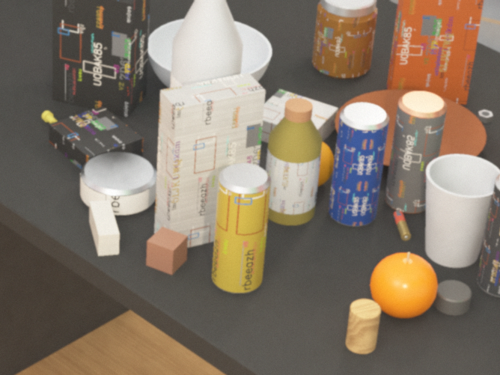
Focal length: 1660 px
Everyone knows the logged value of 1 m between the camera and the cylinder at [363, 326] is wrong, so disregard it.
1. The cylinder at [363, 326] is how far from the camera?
1.64 m
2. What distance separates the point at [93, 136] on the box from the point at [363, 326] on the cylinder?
0.45 m
